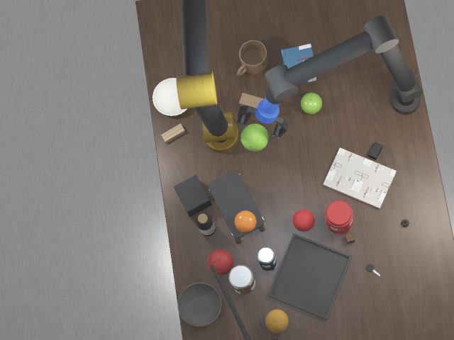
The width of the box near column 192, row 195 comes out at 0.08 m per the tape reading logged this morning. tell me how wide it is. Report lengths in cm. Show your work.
True size = 8.0 cm (your figure)
No estimate is needed, so the answer is 8.0 cm.
